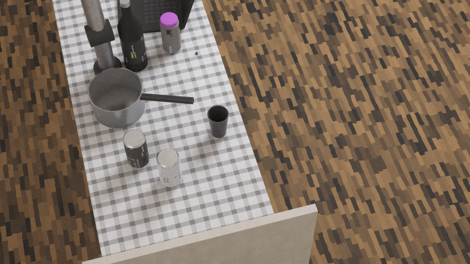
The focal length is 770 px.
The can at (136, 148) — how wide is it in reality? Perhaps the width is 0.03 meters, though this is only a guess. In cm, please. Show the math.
Distance ~ 224.0 cm
Endpoints: (125, 151), (146, 146)
Span in pixels = sqrt((146 - 125)**2 + (151 - 146)**2) = 22 px
Real span = distance * span in pixels / focal length = 224.0 * 22 / 770 = 6.4 cm
